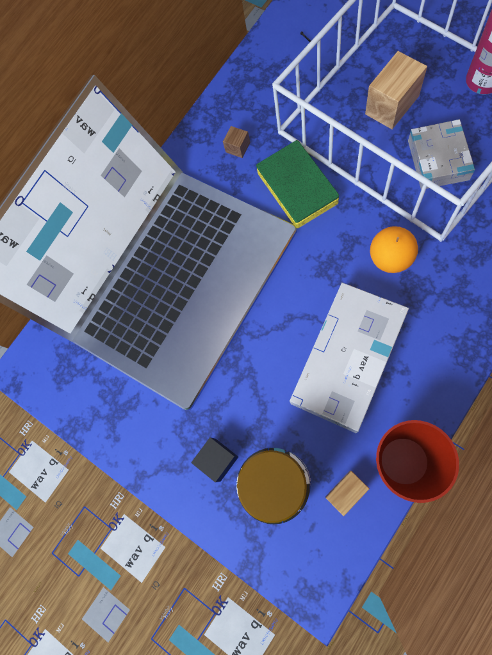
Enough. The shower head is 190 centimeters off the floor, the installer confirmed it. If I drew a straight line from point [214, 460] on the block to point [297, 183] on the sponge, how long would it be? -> 40.4 centimeters.
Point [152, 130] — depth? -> 122.7 centimeters.
